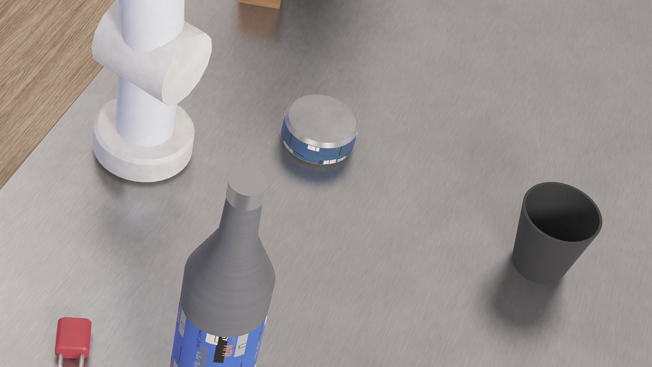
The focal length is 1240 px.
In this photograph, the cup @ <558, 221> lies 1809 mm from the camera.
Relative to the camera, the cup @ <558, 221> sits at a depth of 1809 mm.
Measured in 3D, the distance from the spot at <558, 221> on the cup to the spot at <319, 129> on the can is 377 mm.
